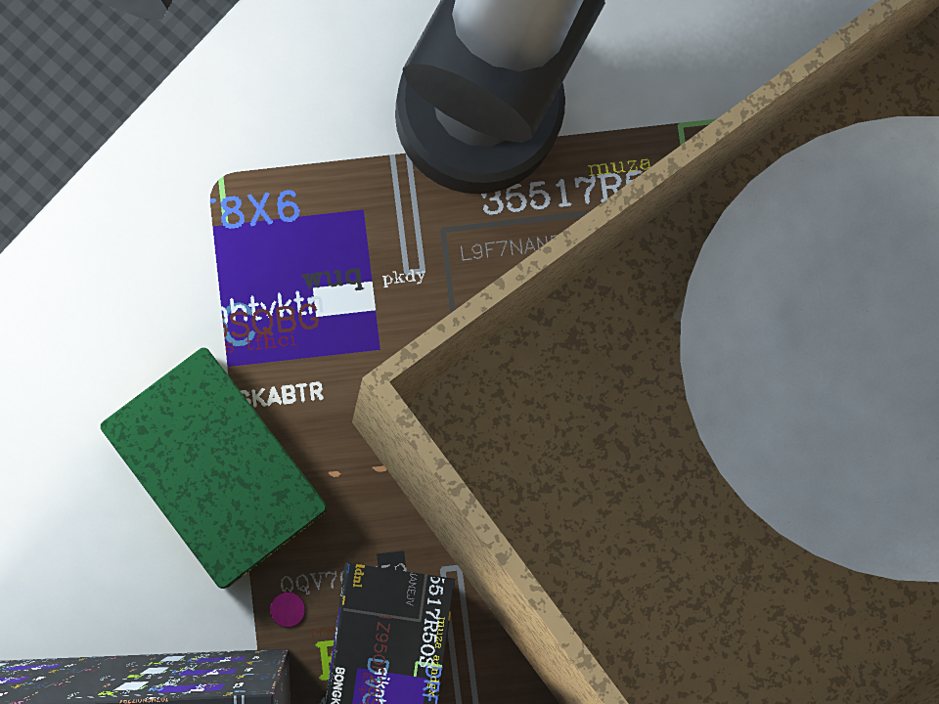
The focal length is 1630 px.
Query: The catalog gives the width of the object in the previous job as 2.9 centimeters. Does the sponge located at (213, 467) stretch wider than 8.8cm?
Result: no
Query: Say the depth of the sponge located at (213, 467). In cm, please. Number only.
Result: 86.9
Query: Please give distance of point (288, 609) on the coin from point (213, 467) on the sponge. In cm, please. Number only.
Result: 9
